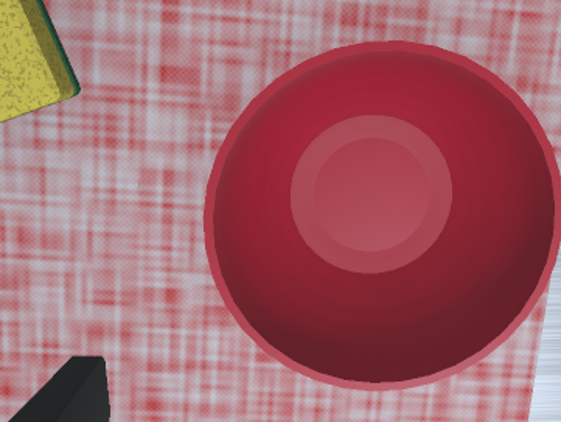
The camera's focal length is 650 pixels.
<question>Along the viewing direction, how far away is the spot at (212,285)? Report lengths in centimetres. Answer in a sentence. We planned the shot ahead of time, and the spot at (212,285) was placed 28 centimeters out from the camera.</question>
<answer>No need to estimate: it's 28 centimetres.</answer>
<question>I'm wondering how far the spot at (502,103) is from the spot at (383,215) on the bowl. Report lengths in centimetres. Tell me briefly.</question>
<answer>Straight line: 7.1 centimetres.</answer>
